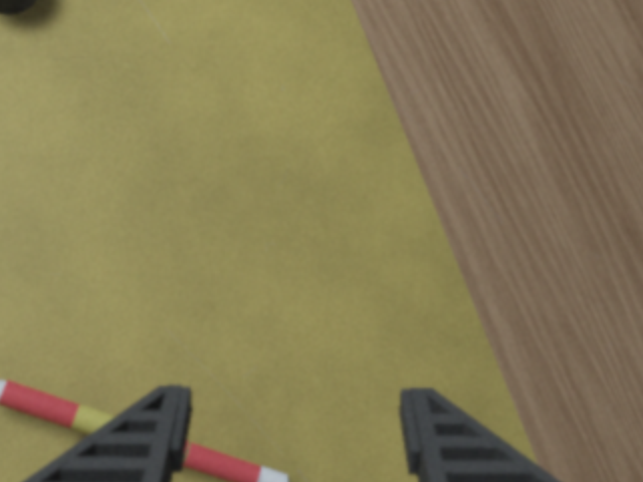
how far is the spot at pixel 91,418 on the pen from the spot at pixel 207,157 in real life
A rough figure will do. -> In the real scene, the spot at pixel 91,418 on the pen and the spot at pixel 207,157 are separated by 10 centimetres, point to point.
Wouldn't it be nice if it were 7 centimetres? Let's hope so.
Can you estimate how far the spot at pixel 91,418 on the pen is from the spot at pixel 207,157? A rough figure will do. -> From the spot at pixel 91,418 on the pen to the spot at pixel 207,157 it is 10 centimetres.
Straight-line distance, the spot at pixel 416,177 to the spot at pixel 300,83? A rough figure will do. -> The distance from the spot at pixel 416,177 to the spot at pixel 300,83 is 6 centimetres.
